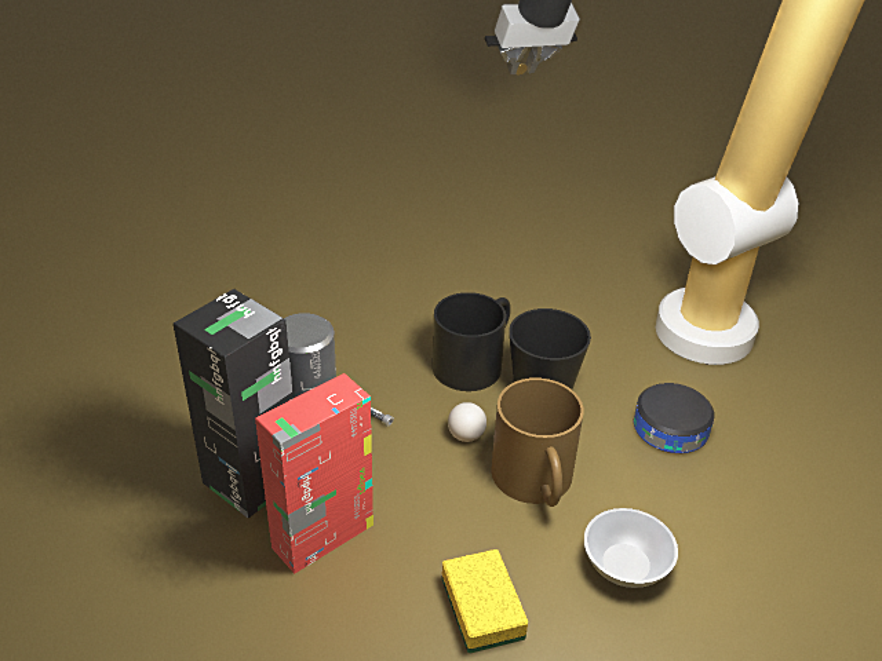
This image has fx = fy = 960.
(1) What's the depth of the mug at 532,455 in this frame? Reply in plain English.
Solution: About 94.9 cm.
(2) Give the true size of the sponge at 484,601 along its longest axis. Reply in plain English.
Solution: Around 8.8 cm, longest side.
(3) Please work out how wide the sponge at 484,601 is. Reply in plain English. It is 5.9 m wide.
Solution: About 5.9 cm, going by the photo. Is 5.9 m a typo?
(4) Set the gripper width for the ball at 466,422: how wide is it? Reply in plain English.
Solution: 4 cm wide.
